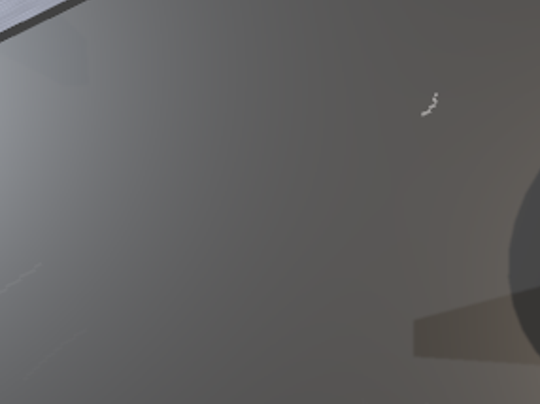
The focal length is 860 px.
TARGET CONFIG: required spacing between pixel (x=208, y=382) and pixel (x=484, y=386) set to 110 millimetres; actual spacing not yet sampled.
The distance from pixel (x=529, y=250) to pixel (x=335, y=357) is 50 millimetres.
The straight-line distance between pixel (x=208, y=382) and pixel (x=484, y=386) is 64 millimetres.
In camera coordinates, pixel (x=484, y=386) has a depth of 195 millimetres.
